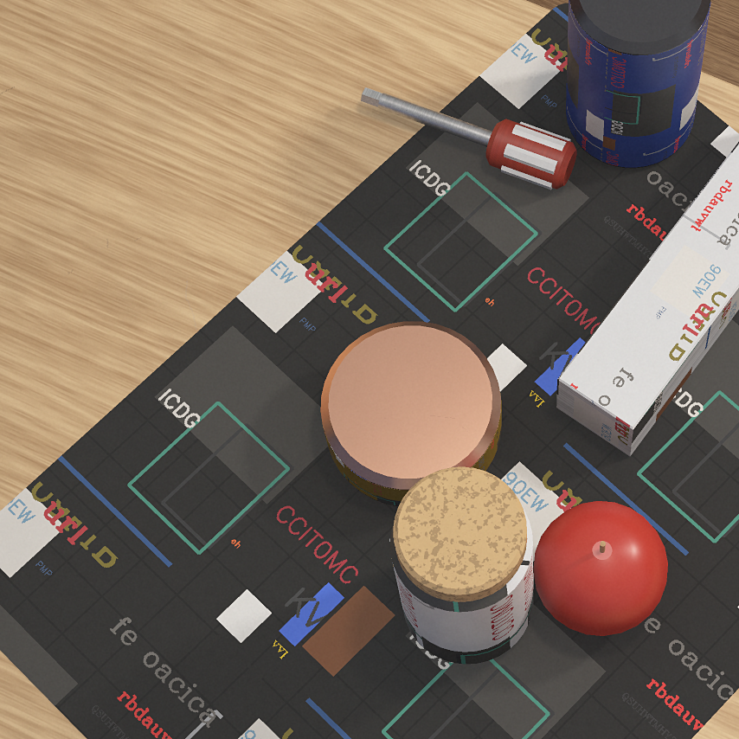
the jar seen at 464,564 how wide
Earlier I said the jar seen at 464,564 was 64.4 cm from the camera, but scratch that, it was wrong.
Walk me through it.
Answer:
Distance ≈ 91.5 cm
Opposite edges: (394, 566), (532, 564)
Size in pixels = √((532 − 394)² + (566 − 564)²) = 138 px
Focal length ≈ 2150 px
Actual size = distance × size in pixels ÷ focal length = 91.5 × 138 ÷ 2150 = 5.9 cm
